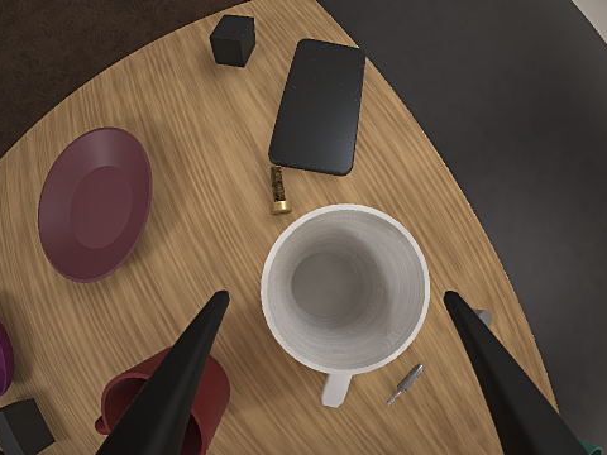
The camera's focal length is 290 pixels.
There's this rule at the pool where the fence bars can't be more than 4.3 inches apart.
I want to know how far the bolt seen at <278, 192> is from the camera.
The camera is separated from the bolt seen at <278, 192> by 9.3 inches.
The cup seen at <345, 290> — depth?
Seen from the camera, the cup seen at <345, 290> lies at a depth of 9.3 inches.
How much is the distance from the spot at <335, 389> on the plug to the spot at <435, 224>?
The distance from the spot at <335, 389> on the plug to the spot at <435, 224> is 6.9 inches.
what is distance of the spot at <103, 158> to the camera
The depth at the spot at <103, 158> is 9.4 inches.
